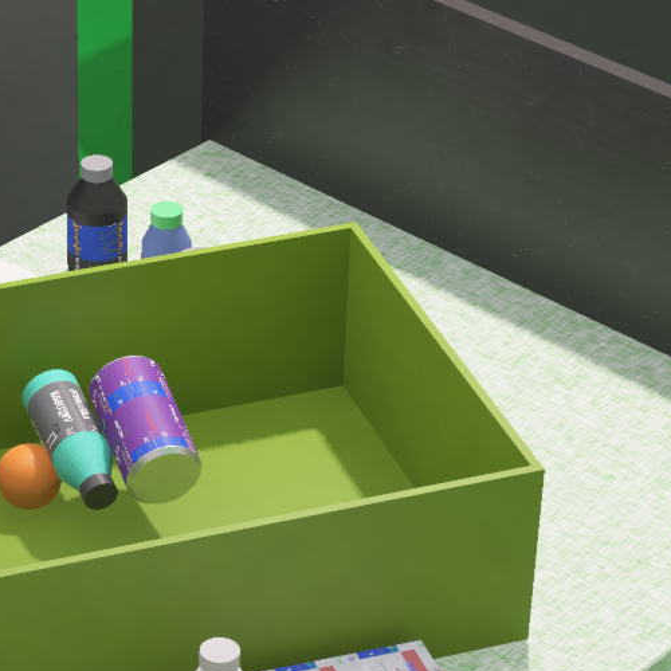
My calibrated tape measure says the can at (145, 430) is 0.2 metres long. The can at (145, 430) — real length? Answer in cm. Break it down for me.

Actual size ≈ 20.0 cm (as stated)
No estimate is needed, so the answer is 20.0 cm.
